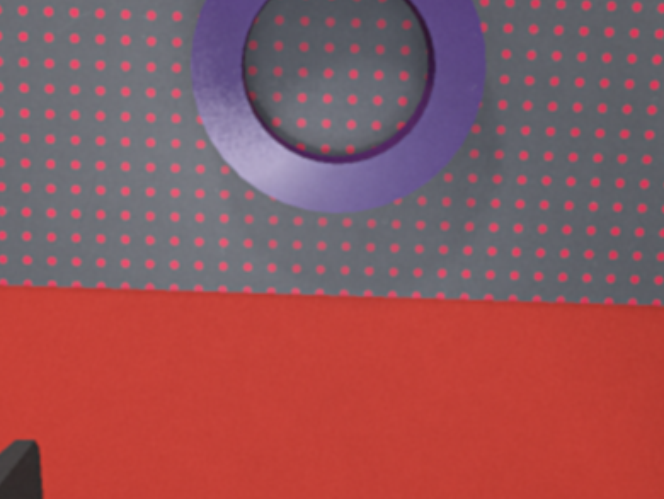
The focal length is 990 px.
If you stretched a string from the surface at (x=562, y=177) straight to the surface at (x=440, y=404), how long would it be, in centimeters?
11cm
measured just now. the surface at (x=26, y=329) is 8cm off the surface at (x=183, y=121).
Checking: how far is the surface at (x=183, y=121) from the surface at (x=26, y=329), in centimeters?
8cm
